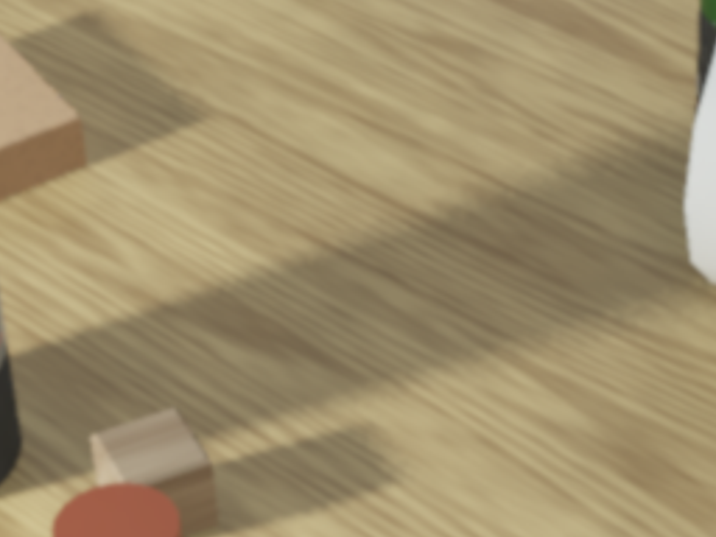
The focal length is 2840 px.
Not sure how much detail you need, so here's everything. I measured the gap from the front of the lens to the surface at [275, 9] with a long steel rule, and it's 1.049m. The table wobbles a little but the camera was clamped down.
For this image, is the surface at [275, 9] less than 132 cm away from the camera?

Yes

